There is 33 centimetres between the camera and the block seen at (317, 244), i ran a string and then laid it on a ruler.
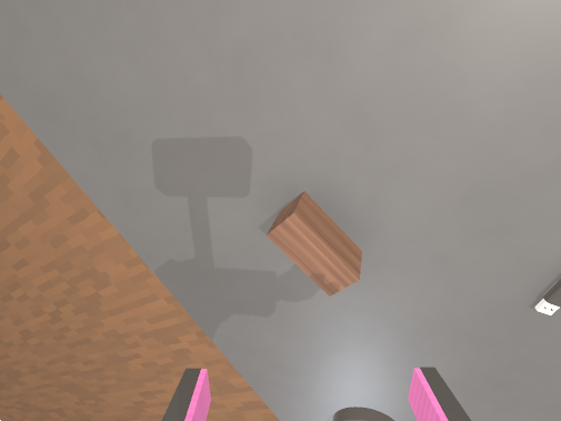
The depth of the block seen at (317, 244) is 33 centimetres.
